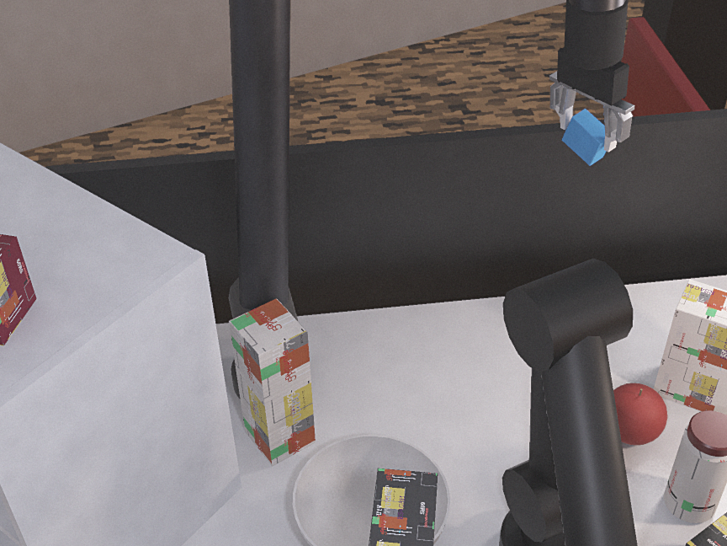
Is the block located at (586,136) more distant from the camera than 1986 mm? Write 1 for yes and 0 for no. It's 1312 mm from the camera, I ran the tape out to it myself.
0

